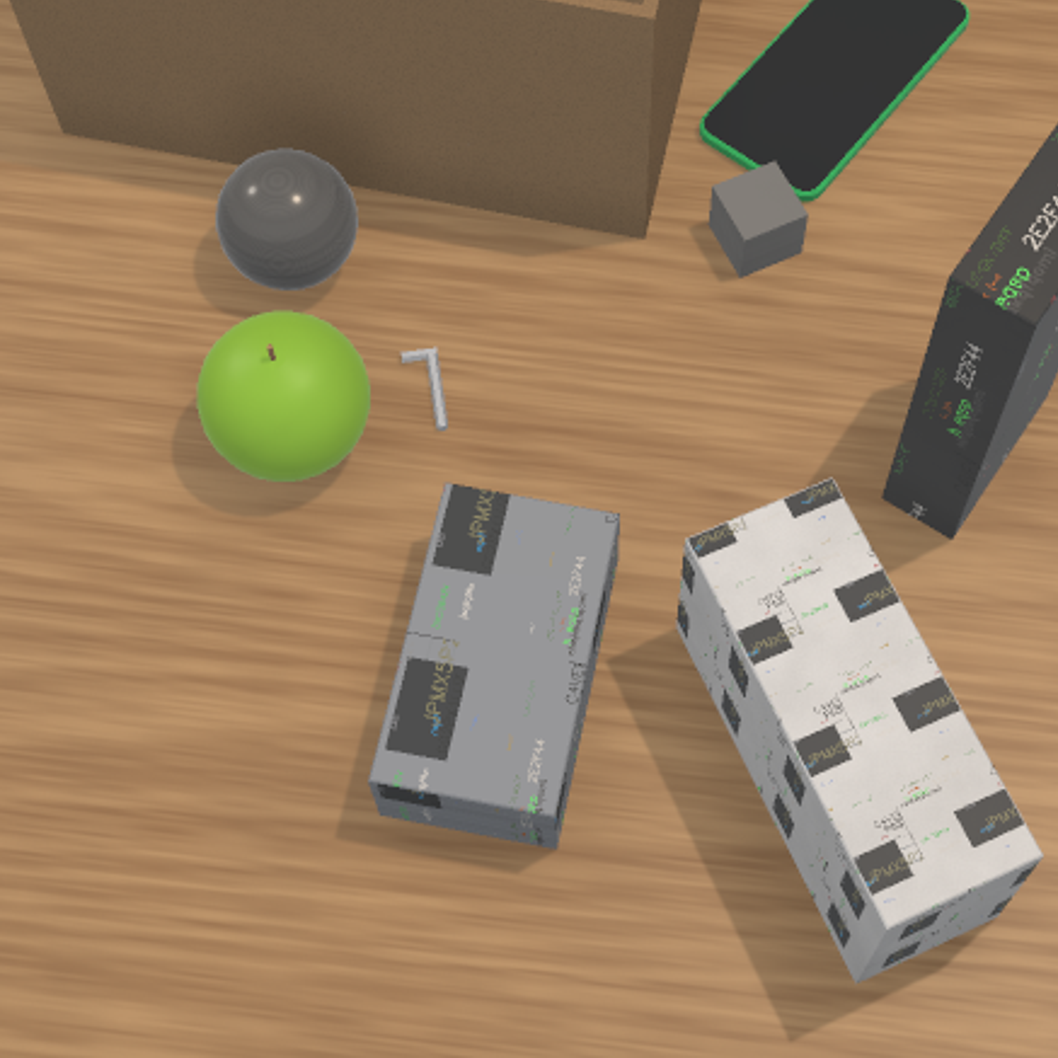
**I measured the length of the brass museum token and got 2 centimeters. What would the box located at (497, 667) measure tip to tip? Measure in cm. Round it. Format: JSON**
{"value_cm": 14}

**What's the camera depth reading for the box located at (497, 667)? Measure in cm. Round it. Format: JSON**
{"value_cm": 84}

